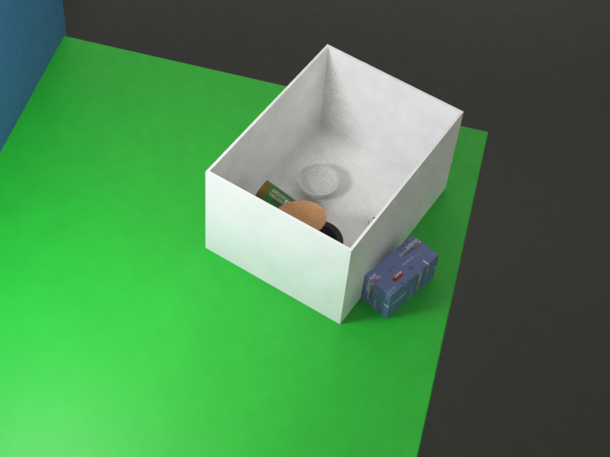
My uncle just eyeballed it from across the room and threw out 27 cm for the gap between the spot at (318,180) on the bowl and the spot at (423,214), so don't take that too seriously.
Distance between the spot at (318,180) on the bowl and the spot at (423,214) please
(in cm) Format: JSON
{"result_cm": 22}

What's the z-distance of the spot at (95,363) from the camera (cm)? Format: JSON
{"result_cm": 218}

